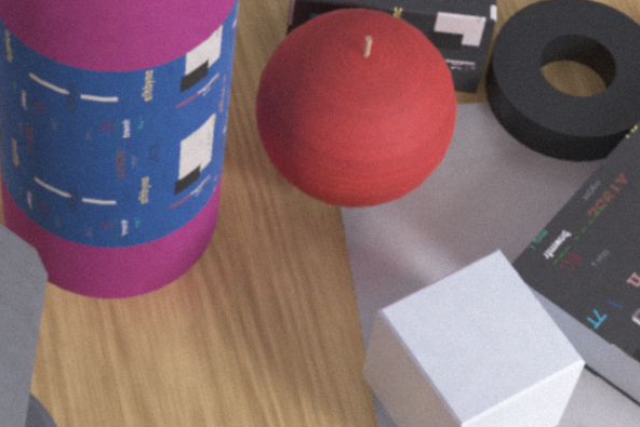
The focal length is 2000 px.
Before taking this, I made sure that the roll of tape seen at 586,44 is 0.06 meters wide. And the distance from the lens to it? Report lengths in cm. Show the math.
Actual size = 6.0 cm (your figure)
Edges: (507, 19), (630, 130)
Size in the image = sqrt((630 - 507)^2 + (130 - 19)^2) = 166 px
Depth = focal length * actual size / size in the image = 2000 * 6.0 / 166 = 72.3 cm
